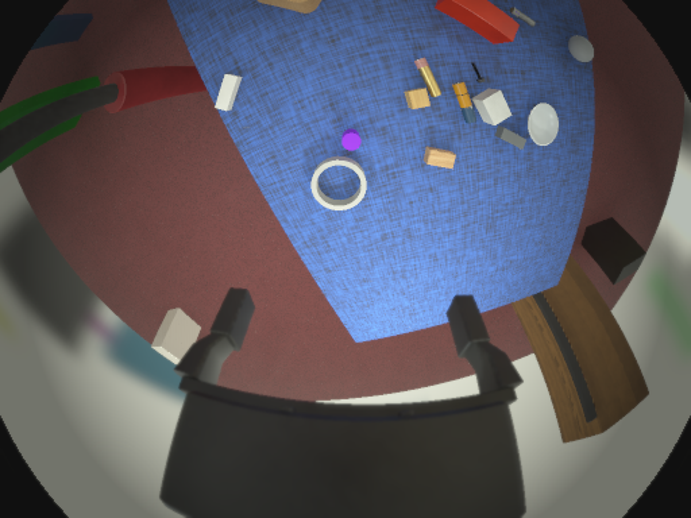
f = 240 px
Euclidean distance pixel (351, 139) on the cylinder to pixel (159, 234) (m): 1.948
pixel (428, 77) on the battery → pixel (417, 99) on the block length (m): 0.043
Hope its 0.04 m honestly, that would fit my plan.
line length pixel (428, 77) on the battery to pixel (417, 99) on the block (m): 0.043
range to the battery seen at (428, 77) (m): 0.262
